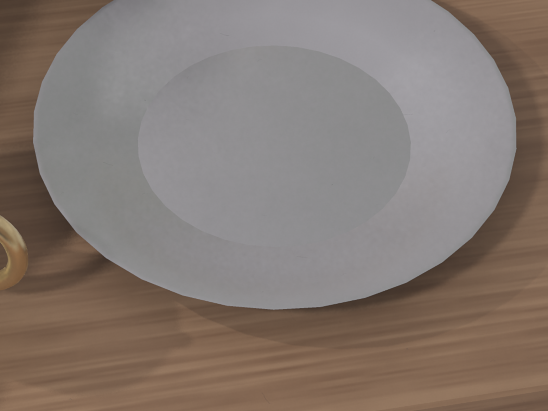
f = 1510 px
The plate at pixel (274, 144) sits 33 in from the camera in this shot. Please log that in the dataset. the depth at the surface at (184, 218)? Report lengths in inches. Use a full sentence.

The distance from the camera to the surface at (184, 218) is 31.6 in.

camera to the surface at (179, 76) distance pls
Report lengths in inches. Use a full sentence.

The camera is separated from the surface at (179, 76) by 34.3 in.

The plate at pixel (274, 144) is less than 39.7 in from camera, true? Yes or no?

Yes

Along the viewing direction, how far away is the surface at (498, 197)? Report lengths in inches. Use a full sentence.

The surface at (498, 197) has a depth from the camera of 31 in.

